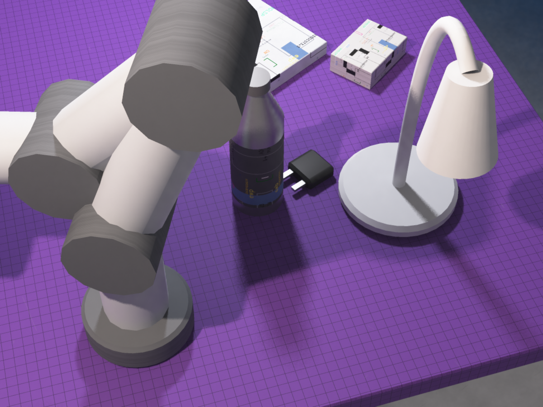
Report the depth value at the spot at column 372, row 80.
117.8 cm
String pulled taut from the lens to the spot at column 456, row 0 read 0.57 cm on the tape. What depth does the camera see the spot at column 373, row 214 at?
103.2 cm
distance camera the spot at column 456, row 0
0.57 cm can't be right. It looks like about 130.3 cm.
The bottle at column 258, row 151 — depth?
97.1 cm
